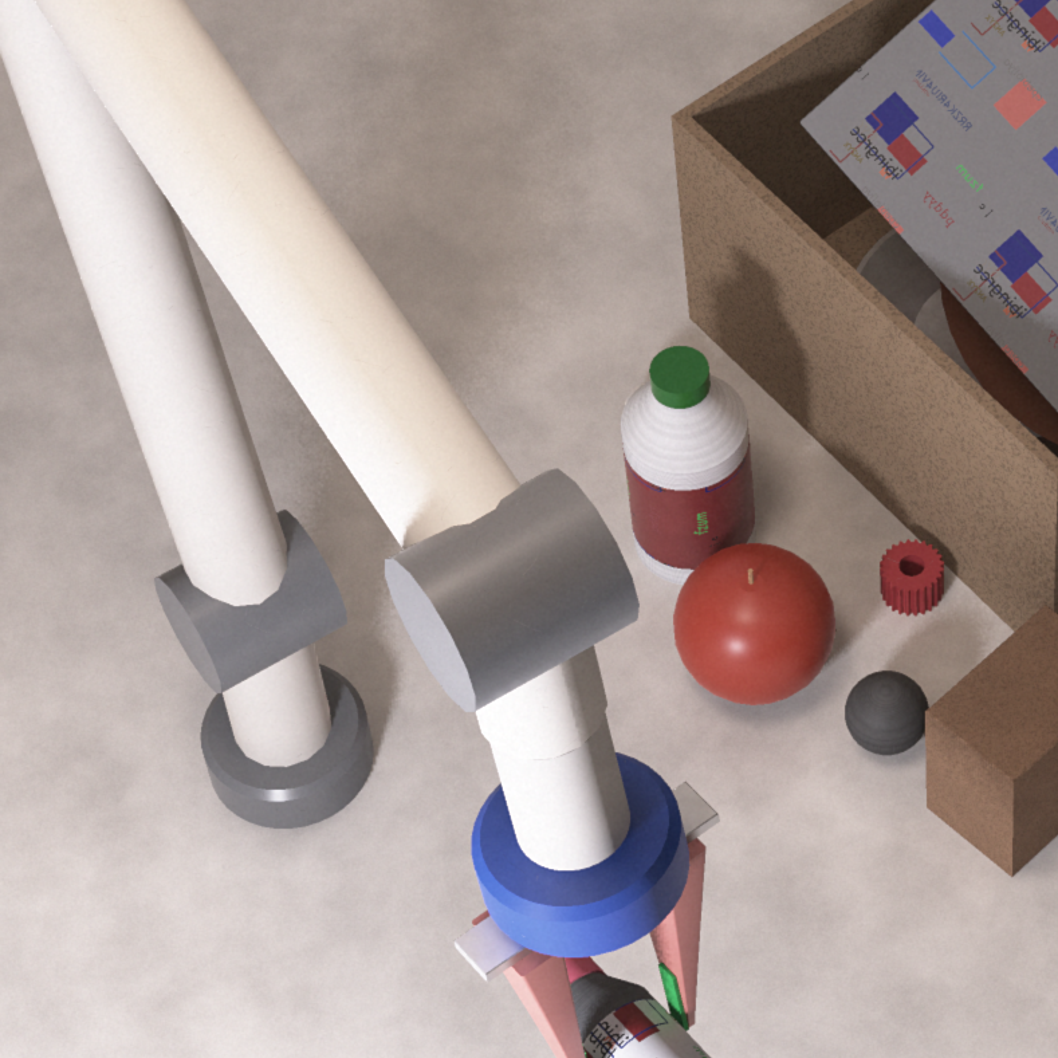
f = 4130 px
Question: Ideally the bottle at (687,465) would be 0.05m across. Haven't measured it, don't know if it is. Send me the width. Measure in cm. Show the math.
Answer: Depth ≈ 209.0 cm
Edge pixels: (627, 470), (749, 457)
Apparent size = √((749 - 627)² + (470 - 457)²) = 123 px
Actual size = depth × apparent size / focal length = 209.0 × 123 / 4130 = 6.2 cm
